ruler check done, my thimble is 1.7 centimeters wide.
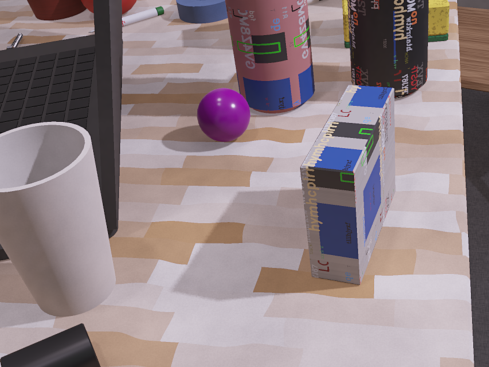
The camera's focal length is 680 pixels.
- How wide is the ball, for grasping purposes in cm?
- About 3.8 centimeters.
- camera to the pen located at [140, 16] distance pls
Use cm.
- Close to 74.1 centimeters.
